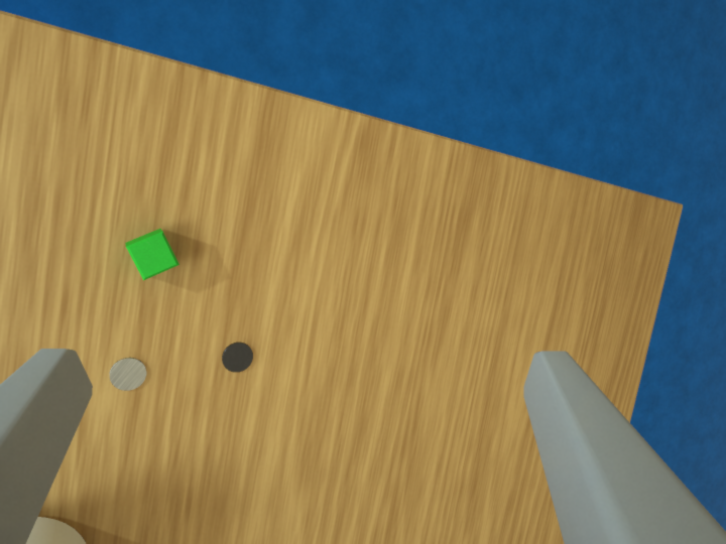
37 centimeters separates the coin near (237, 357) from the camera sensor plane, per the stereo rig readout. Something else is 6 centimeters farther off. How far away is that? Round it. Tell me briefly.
Going by the figure you gave, it's 43 centimeters.
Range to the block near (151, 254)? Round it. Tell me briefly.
The camera is 32 centimeters from the block near (151, 254).
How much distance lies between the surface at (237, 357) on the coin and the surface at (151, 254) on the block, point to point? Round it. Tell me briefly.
It comes to 10 centimeters.
